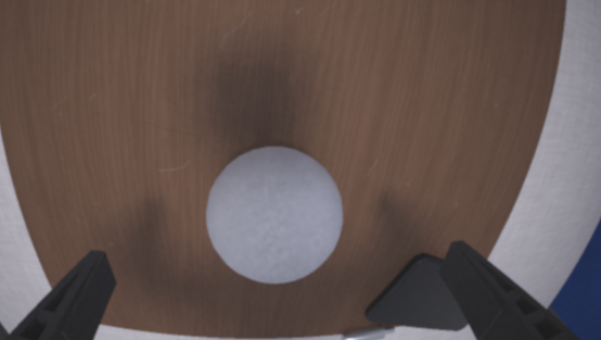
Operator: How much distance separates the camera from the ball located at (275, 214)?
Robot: approximately 100 mm
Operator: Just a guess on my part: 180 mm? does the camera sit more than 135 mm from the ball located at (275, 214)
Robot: nope
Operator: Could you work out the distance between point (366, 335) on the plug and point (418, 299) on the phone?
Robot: approximately 50 mm
